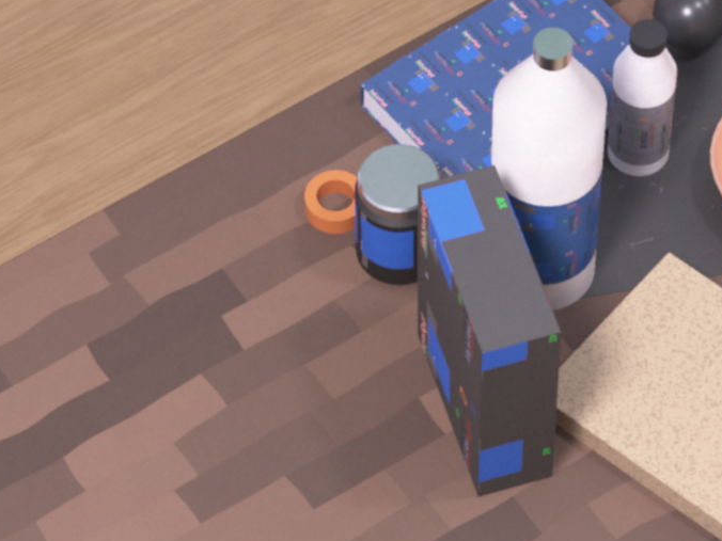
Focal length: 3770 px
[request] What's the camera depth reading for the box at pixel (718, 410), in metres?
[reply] 3.01 m
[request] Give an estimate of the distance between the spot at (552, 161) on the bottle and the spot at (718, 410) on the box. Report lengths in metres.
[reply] 0.26 m
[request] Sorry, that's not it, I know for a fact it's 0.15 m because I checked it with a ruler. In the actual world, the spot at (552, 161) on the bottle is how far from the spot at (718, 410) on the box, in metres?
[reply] 0.15 m
